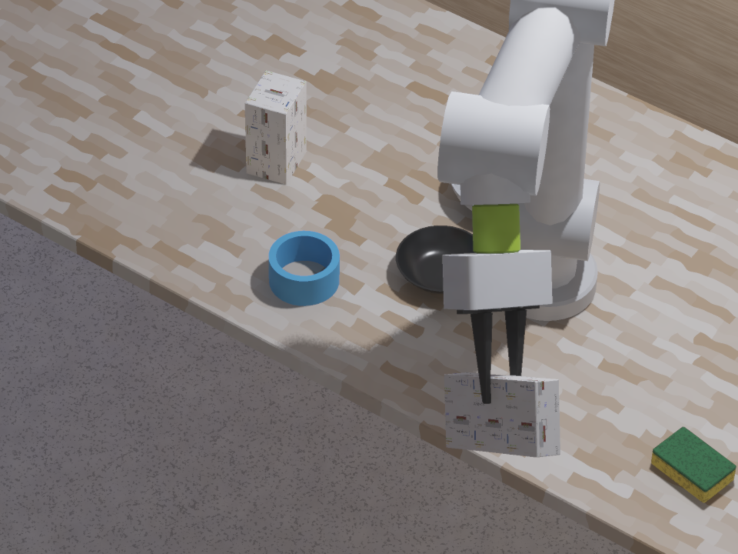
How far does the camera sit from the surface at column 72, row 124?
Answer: 3.94 metres.
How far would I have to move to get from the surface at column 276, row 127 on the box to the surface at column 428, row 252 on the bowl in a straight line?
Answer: 0.27 metres.
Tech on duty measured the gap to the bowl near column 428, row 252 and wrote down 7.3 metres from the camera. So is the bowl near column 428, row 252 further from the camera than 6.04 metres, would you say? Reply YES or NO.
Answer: YES.
